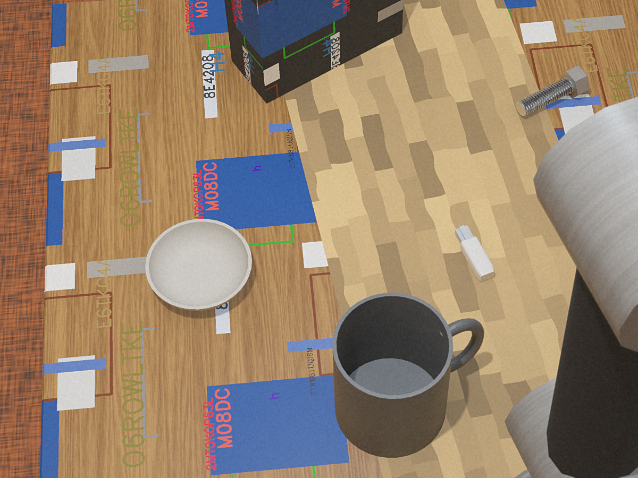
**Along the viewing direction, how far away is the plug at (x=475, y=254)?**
Around 1190 mm

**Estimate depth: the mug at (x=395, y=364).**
Around 1143 mm

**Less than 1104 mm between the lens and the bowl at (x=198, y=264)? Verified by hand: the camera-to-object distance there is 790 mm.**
Yes

